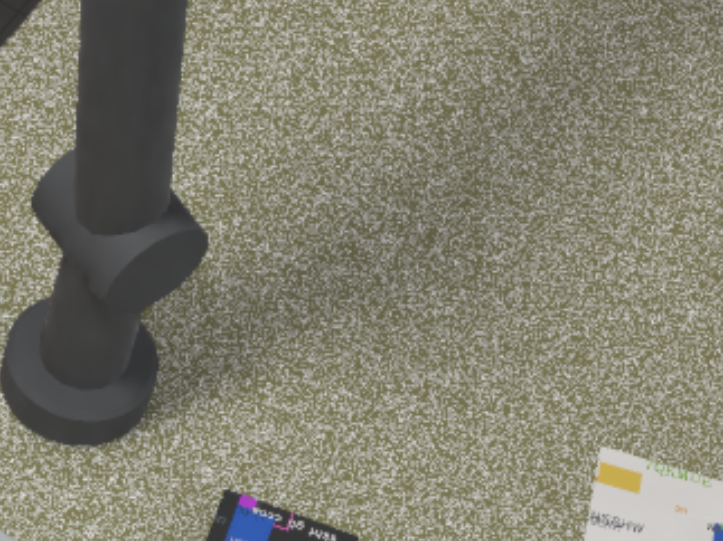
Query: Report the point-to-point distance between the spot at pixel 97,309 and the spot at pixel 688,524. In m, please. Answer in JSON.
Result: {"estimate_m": 0.39}
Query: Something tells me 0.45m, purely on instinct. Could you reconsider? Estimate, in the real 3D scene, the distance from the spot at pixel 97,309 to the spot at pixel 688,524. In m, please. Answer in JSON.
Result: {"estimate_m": 0.39}
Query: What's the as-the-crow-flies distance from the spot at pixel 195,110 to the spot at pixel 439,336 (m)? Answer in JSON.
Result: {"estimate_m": 0.22}
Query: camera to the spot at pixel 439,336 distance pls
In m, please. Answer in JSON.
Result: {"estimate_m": 2.02}
